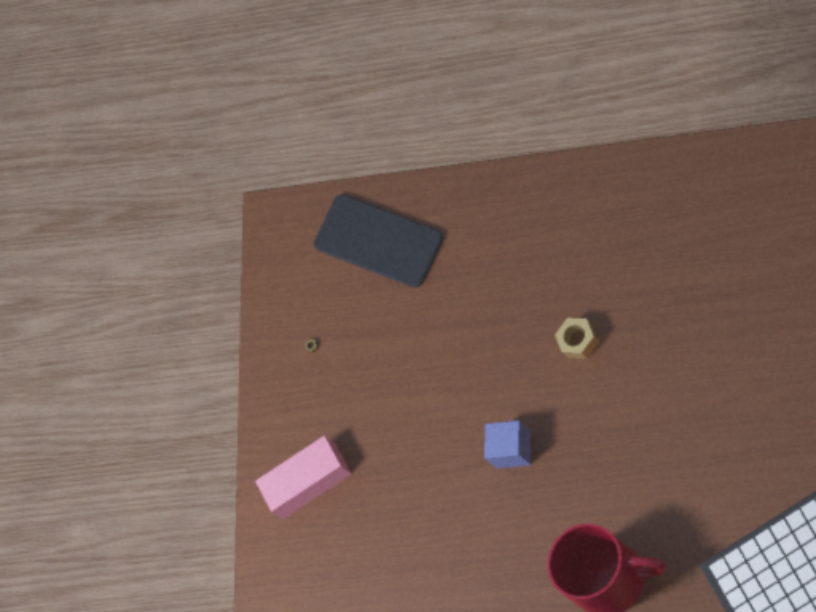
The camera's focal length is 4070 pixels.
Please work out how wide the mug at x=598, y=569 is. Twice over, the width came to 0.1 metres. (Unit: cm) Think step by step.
Actual size = 10.0 cm, as given
So the width is 10.0 cm.
